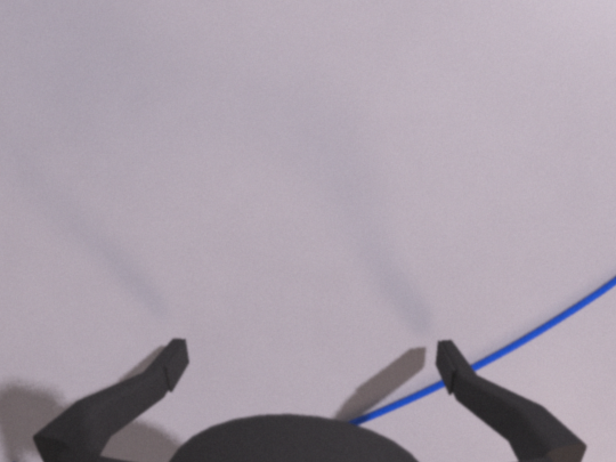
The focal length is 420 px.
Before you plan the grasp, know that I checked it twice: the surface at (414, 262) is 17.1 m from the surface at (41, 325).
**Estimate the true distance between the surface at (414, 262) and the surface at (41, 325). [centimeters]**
It looks closer to 17.1 centimeters, so I'd double-check that 17.1 m.

